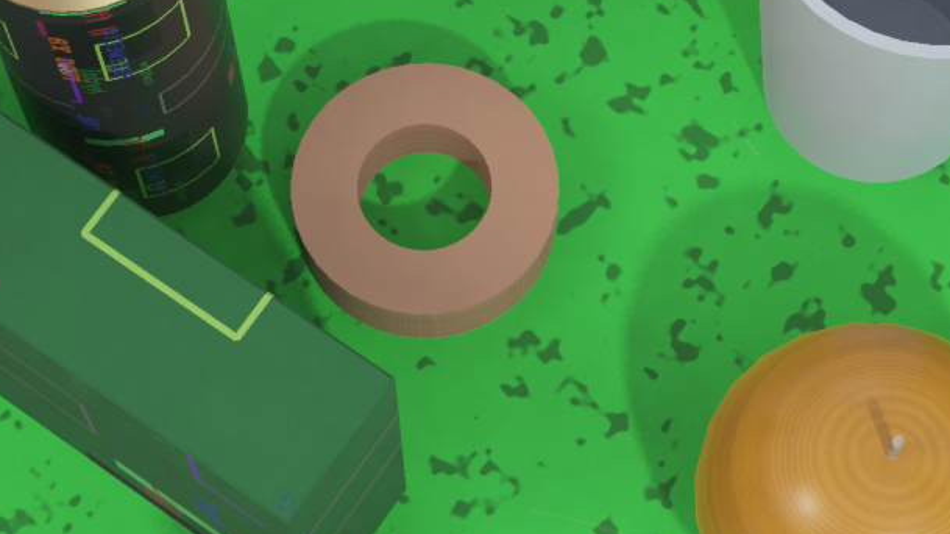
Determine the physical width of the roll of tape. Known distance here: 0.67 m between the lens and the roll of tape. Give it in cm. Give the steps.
Depth ≈ 67.0 cm (as stated)
Edges: (292, 201), (557, 201)
Apparent span = 557 − 292 = 265 px
Focal length ≈ 2820 px
Actual span = depth × apparent span ÷ focal length = 67.0 × 265 ÷ 2820 = 6.3 cm
